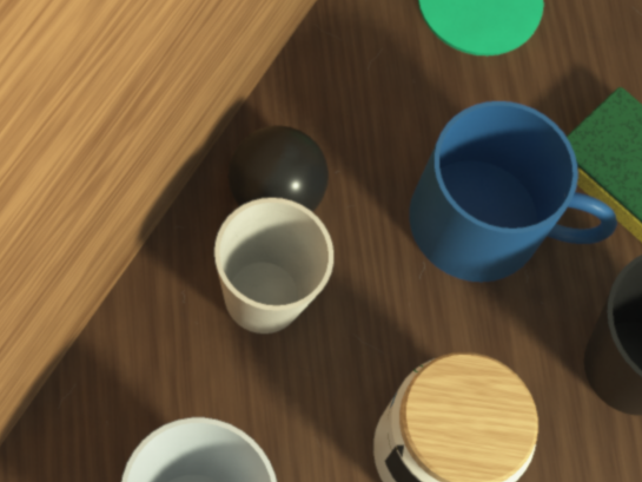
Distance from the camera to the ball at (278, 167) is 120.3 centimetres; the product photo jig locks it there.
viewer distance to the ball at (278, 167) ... 120.3 centimetres
